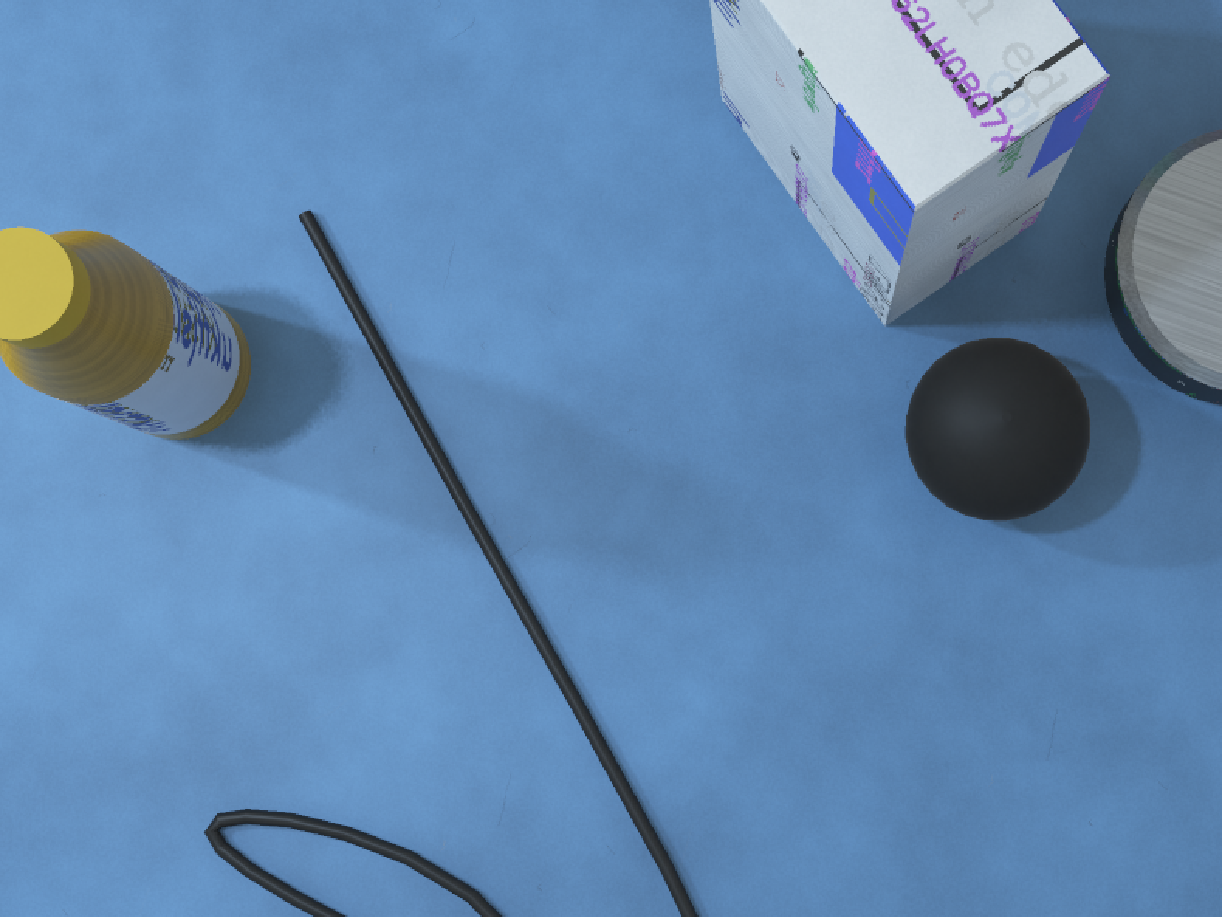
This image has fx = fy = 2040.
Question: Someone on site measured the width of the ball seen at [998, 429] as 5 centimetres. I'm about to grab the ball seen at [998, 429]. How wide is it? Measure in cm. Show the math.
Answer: Physical size = 5.0 cm (given)
No estimate is needed, so the answer is 5.0 cm.
